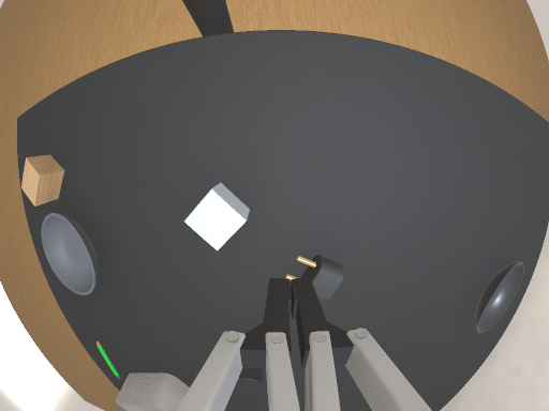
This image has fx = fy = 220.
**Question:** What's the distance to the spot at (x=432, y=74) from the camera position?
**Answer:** 14.4 centimeters or so.

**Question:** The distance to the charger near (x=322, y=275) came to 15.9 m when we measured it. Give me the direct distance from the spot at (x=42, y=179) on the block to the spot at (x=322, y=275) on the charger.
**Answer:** Somewhere around 27.5 centimeters.

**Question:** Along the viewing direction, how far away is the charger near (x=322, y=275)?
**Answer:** That 15.9 m doesn't fit this picture. I'd estimate 15.9 centimeters.

